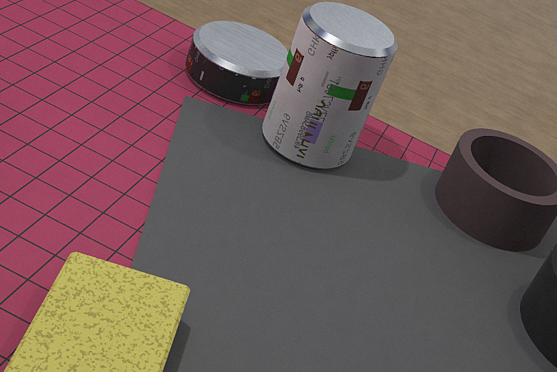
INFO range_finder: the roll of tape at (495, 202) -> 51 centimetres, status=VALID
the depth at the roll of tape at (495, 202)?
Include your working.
Depth ≈ 51.0 cm (as stated)
So the depth is 51.0 cm.
